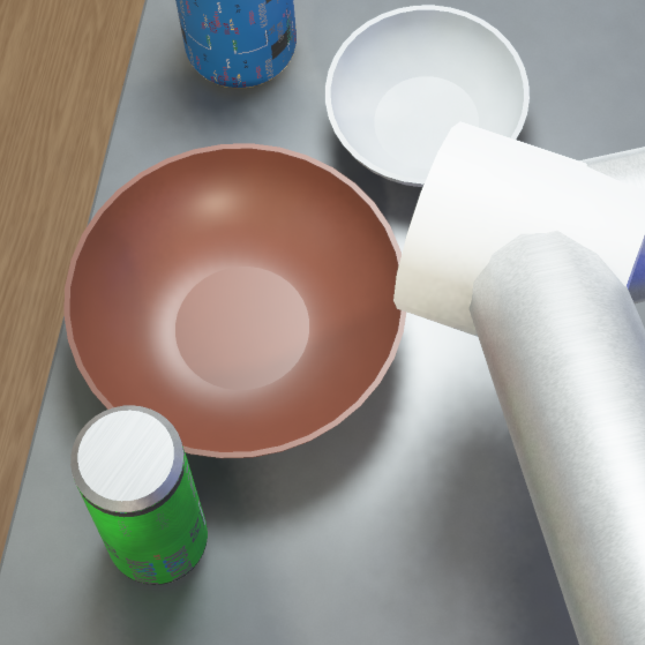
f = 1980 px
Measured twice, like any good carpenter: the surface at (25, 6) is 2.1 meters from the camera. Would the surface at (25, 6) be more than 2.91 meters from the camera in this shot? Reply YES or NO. NO.
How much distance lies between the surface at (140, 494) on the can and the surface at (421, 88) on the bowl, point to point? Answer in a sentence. I get 0.333 meters.
